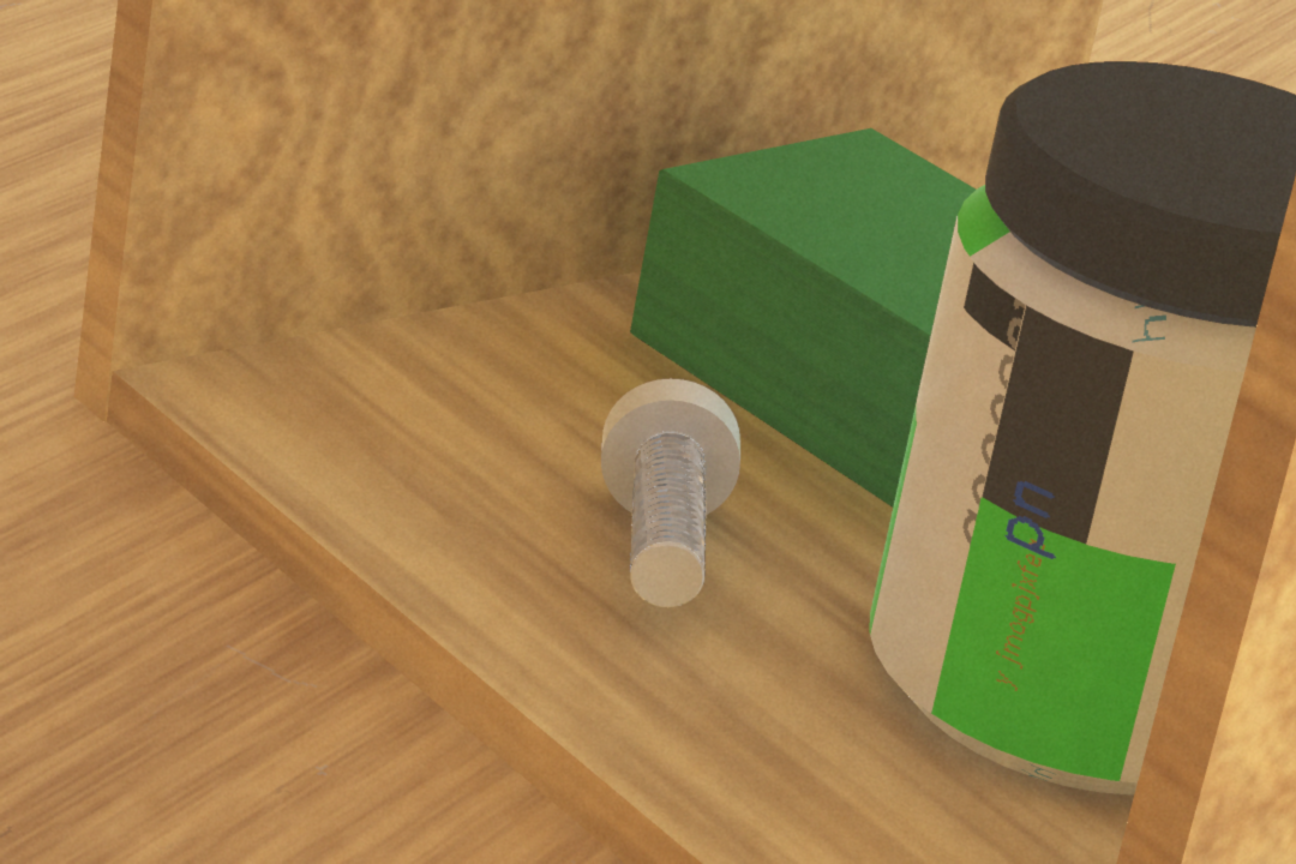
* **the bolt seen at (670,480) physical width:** 2 cm
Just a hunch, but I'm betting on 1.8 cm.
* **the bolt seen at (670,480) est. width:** 2 cm
